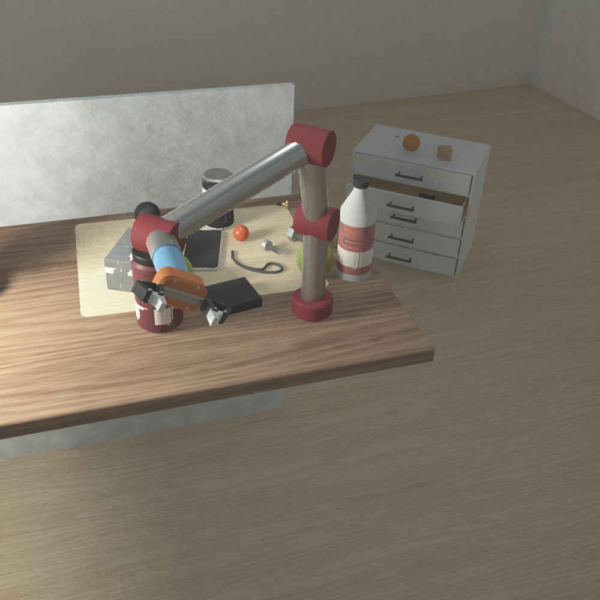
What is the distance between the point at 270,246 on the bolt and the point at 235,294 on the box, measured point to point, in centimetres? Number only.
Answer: 19.7
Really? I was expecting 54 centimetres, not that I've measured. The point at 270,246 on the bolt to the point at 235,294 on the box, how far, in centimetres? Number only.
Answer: 19.7
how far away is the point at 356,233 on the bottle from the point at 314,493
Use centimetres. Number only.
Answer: 108.8
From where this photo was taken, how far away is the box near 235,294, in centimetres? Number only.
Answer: 140.8
